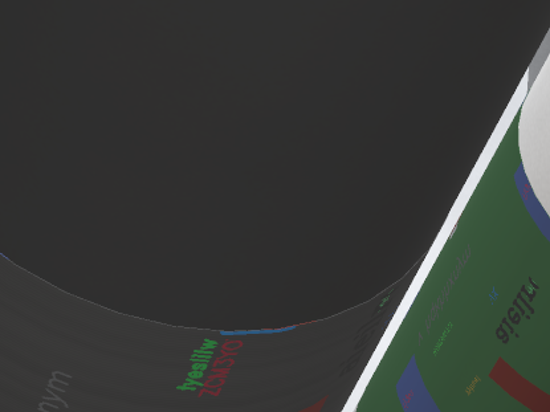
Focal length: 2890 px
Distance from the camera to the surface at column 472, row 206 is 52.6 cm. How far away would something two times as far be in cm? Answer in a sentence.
That would be 105.2 cm.
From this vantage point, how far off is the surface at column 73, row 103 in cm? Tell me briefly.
36.9 cm.
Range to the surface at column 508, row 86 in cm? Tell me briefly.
38.4 cm.
